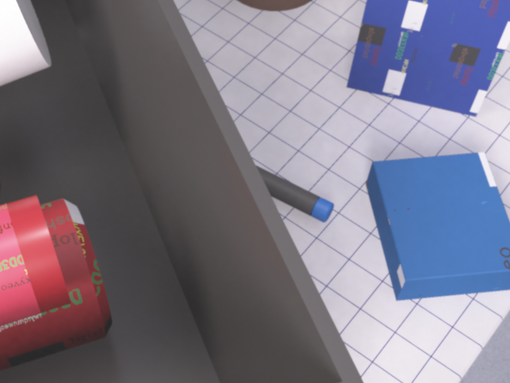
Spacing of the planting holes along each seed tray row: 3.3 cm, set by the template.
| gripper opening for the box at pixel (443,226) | 8.2 cm |
